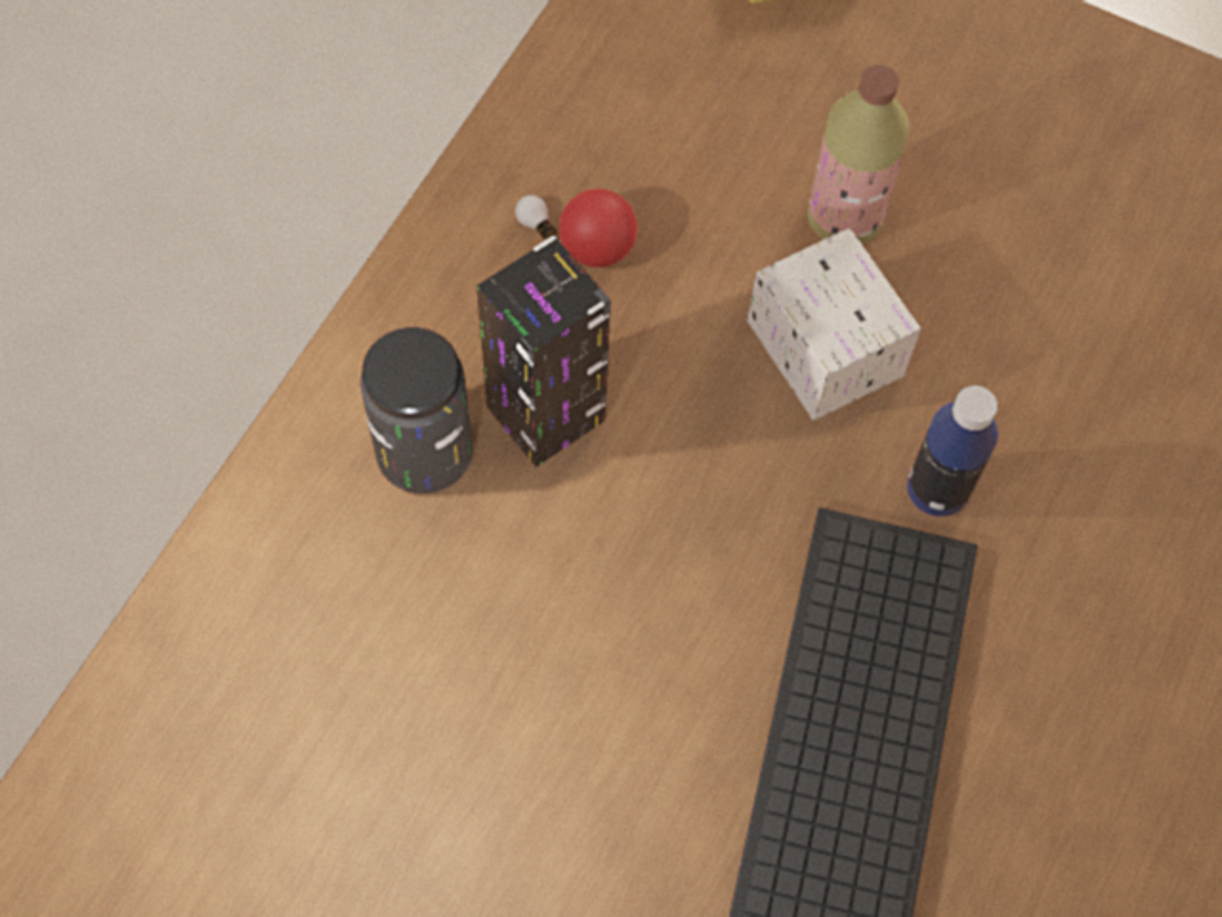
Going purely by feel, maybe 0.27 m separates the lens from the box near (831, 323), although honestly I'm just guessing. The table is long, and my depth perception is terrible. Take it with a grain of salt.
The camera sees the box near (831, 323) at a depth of 1.43 m.
